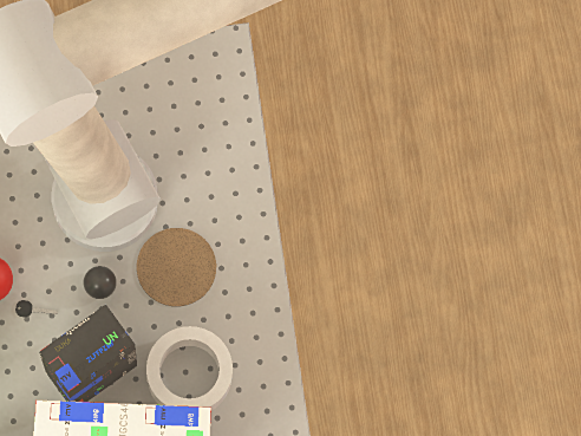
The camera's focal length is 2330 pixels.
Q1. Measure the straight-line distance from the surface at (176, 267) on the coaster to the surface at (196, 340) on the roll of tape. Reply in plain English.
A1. A string stretched from the surface at (176, 267) on the coaster to the surface at (196, 340) on the roll of tape would measure 0.11 metres.

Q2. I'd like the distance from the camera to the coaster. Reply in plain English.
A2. In camera coordinates, the coaster has a depth of 3.03 metres.

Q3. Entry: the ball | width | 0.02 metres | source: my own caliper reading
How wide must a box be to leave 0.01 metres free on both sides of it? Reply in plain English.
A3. It works out to 0.04 metres.

